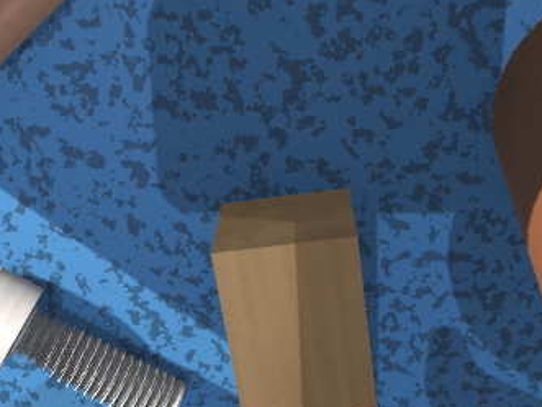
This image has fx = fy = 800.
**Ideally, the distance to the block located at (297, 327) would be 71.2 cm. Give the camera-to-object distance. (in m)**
About 0.144m

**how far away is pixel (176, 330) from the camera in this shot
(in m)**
About 0.171m

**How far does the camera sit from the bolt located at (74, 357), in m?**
About 0.159m

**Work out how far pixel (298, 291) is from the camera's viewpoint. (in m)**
About 0.141m

